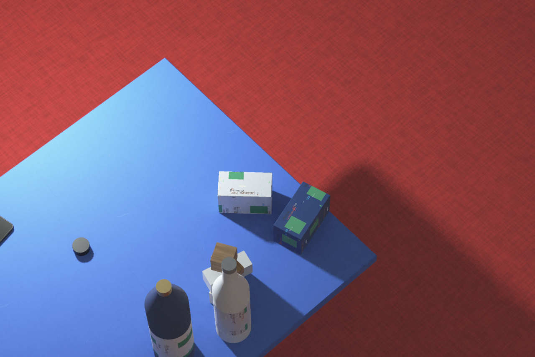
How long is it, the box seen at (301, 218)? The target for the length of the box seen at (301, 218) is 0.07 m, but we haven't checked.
Approx. 0.15 m
